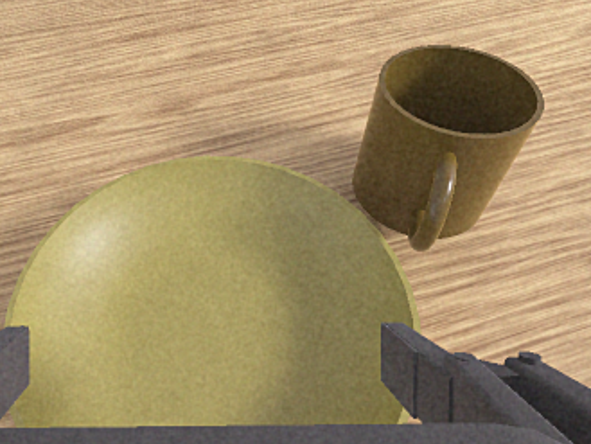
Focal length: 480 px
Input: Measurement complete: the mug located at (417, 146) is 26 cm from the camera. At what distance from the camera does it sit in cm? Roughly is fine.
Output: 26 cm
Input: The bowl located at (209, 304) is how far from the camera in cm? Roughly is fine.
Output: 26 cm
